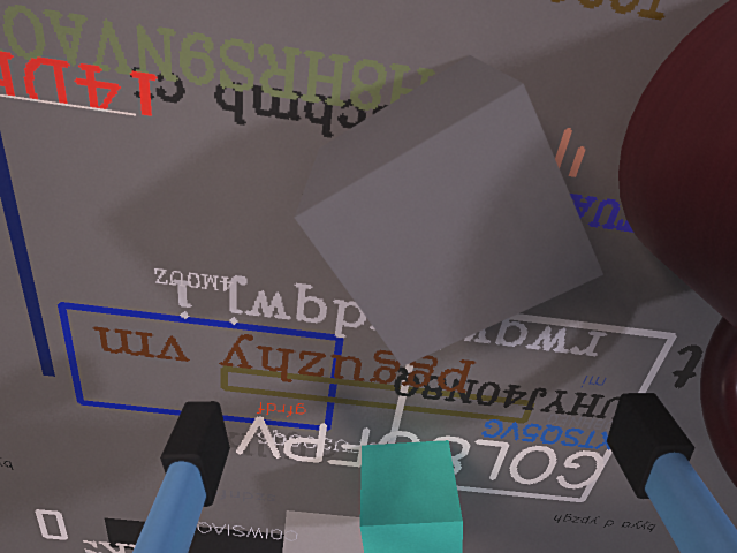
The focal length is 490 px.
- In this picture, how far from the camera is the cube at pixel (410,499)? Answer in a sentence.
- It's roughly 15.6 centimeters from the lens.
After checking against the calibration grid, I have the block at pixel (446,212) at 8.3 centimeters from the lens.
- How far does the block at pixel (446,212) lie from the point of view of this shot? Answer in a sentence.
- That's 8.3 centimeters.
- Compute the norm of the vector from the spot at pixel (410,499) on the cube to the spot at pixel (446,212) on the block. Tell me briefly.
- Straight line: 10.9 centimeters.
